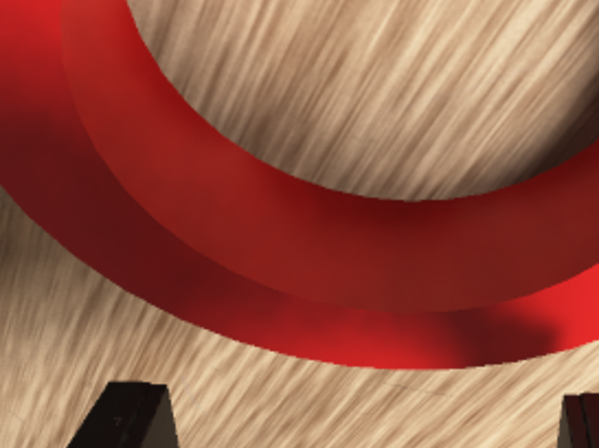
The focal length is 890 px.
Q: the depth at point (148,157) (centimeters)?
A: 12.9
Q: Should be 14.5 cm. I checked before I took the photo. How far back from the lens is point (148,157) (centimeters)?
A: 14.5
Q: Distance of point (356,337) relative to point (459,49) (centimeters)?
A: 5.2
